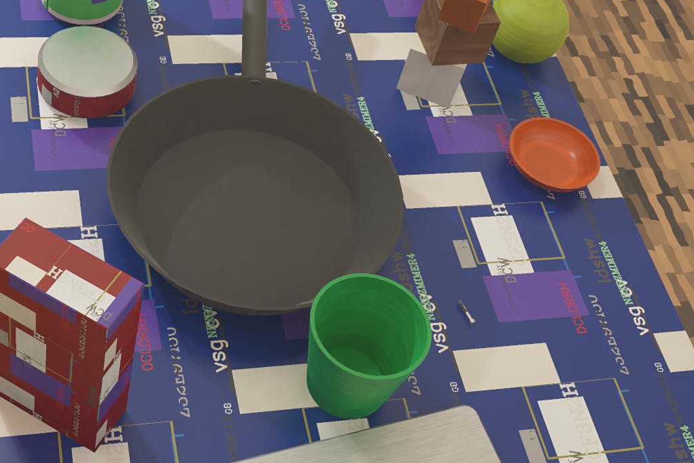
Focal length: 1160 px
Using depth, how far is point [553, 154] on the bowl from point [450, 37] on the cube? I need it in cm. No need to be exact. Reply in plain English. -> The segment joining point [553, 154] on the bowl and point [450, 37] on the cube has a length of 15cm.
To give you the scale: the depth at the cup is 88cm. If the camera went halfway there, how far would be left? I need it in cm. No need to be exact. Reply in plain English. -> That would be 44cm.
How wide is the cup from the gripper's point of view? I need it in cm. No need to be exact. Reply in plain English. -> The width of the cup is 8cm.
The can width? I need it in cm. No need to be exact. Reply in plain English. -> For the can, the width is 8cm.
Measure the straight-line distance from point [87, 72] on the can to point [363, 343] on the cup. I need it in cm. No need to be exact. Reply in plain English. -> Measured in 3D, the distance from point [87, 72] on the can to point [363, 343] on the cup is 33cm.
